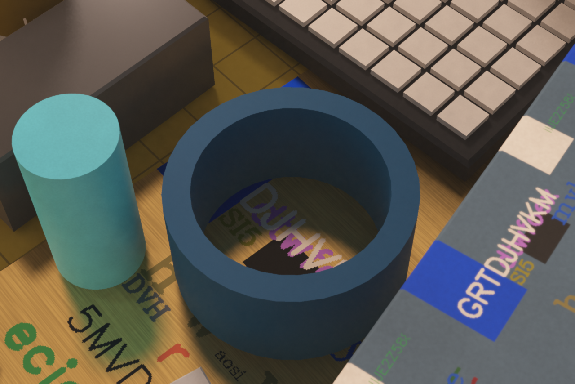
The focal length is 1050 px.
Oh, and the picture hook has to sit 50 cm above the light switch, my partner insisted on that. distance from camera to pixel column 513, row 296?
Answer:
20 cm.
